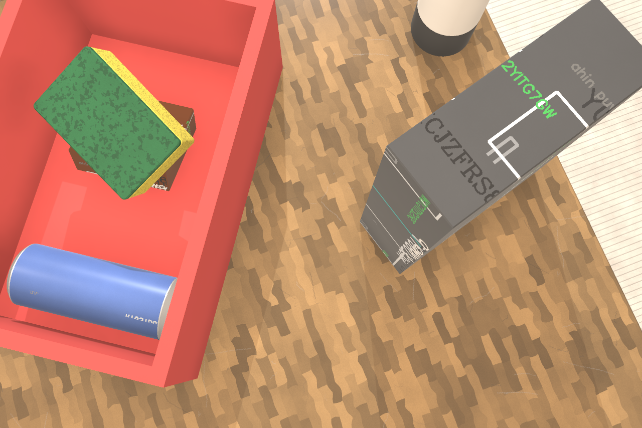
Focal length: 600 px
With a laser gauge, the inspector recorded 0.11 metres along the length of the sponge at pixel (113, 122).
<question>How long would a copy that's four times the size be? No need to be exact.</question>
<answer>0.44 metres.</answer>
